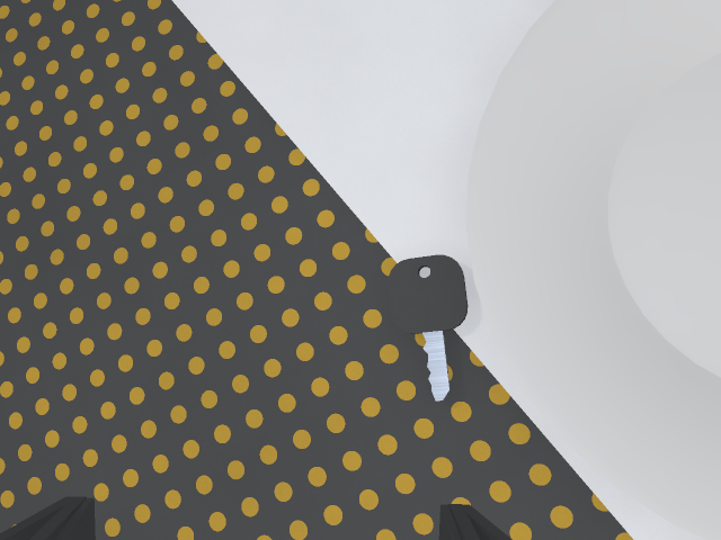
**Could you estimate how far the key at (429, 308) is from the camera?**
About 200 millimetres.

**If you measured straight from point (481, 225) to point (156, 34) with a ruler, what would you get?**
Around 151 millimetres.

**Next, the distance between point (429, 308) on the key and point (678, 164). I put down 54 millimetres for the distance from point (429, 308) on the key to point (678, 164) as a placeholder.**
Estimated: 83 millimetres.

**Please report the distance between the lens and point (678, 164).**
It's about 190 millimetres away.

